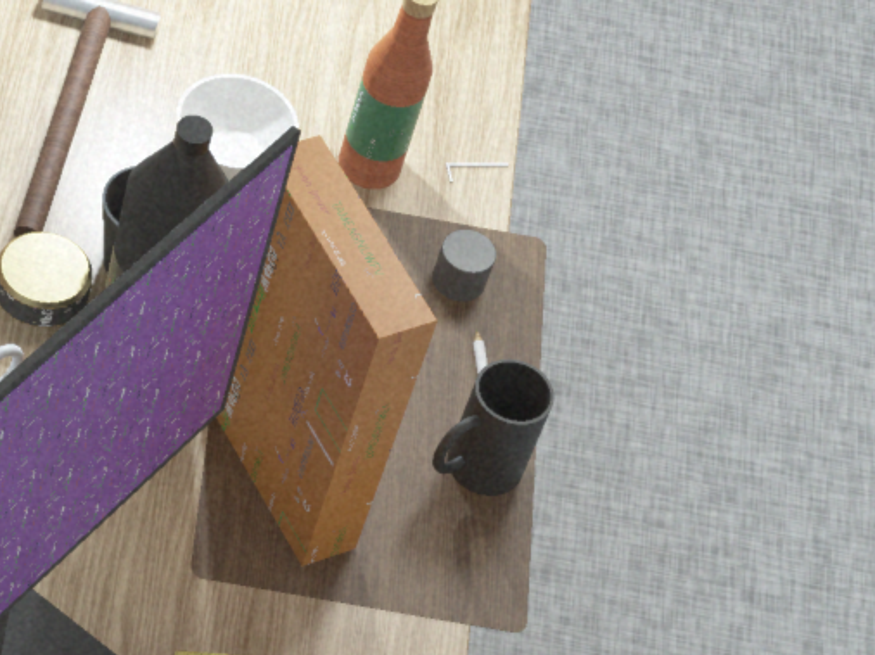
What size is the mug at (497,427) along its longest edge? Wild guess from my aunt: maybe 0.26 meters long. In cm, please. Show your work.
Depth ≈ 263.5 cm
Edges: (466, 488), (529, 363)
Span in pixels = √((529 - 466)² + (488 - 363)²) = 140 px
Focal length ≈ 3070 px
True span = depth × span in pixels / focal length = 263.5 × 140 / 3070 = 12.0 cm
